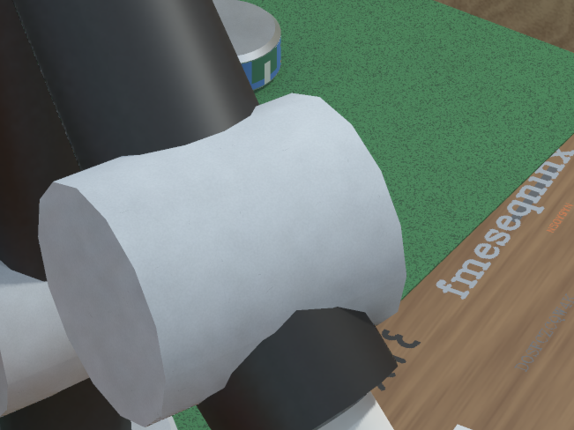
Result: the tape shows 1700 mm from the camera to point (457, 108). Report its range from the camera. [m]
The distance from the camera to point (457, 108) is 1.7 meters.
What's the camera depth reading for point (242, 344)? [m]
The camera is separated from point (242, 344) by 0.85 meters.
